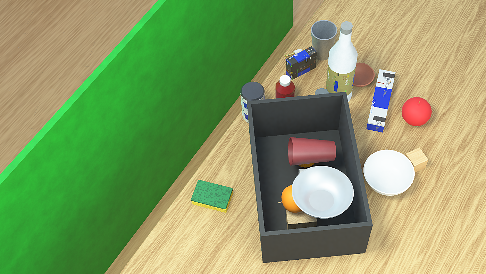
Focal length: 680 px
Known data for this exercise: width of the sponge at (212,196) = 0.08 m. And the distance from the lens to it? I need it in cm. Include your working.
Actual size = 8.0 cm (from the question)
Edge pixels: (208, 208), (215, 183)
Size in pixels = sqrt((215 - 208)^2 + (208 - 183)^2) = 26 px
Distance = focal length * actual size / size in pixels = 680 * 8.0 / 26 = 209.2 cm
